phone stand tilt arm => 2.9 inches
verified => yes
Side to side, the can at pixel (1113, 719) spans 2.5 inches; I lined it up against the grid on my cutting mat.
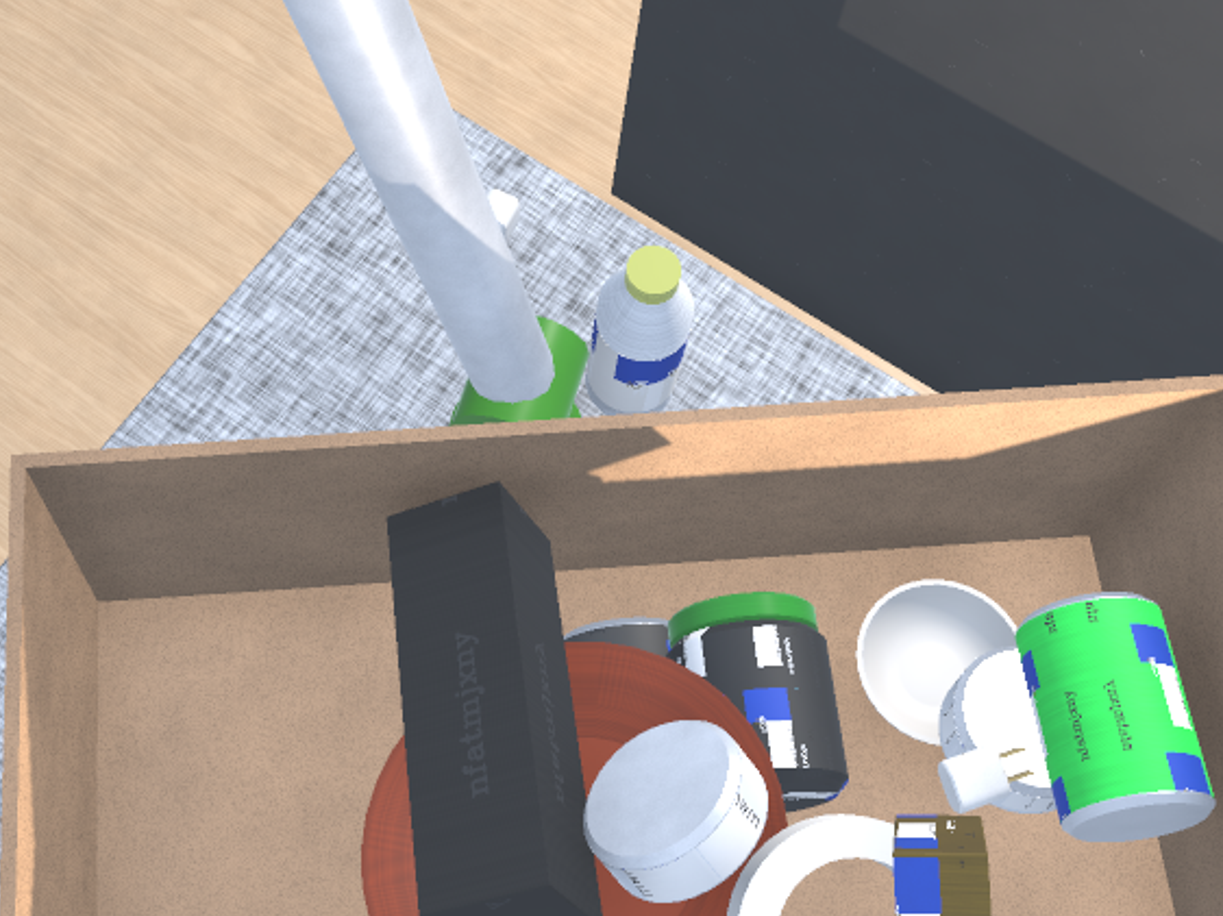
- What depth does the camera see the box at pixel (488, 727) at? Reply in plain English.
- Depth: 31.5 inches.
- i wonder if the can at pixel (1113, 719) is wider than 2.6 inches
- No.
